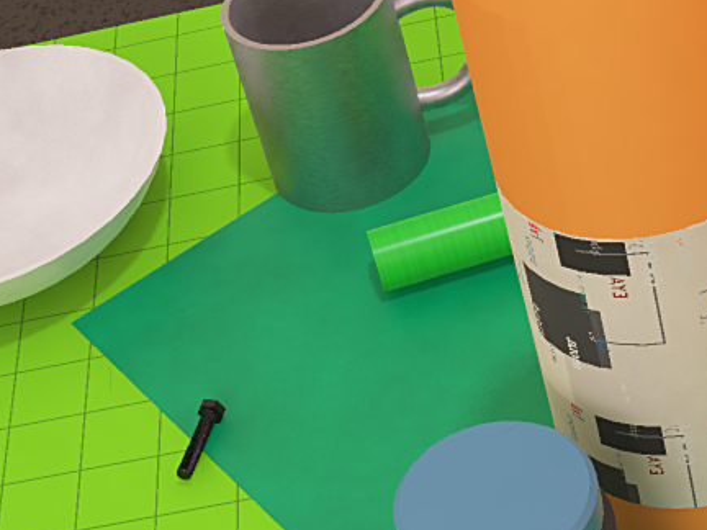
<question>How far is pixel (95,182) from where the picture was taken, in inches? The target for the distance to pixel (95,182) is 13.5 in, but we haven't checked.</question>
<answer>Maybe 37.9 in.</answer>
